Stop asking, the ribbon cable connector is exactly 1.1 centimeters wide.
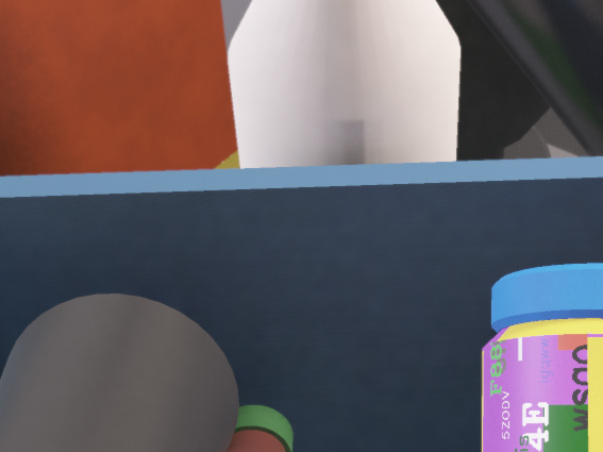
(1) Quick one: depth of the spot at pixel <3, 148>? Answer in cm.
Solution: The range from the camera to the spot at pixel <3, 148> is 80.7 centimeters.
